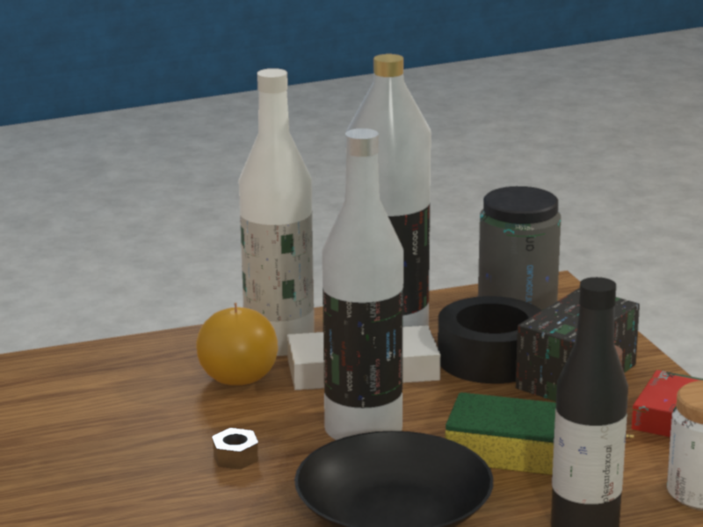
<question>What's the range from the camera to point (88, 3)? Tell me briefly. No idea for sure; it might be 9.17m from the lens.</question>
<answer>The depth at point (88, 3) is 4.62m.</answer>
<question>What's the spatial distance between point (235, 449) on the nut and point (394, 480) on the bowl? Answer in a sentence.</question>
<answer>Taking depth into account, point (235, 449) on the nut and point (394, 480) on the bowl are 0.15m apart.</answer>
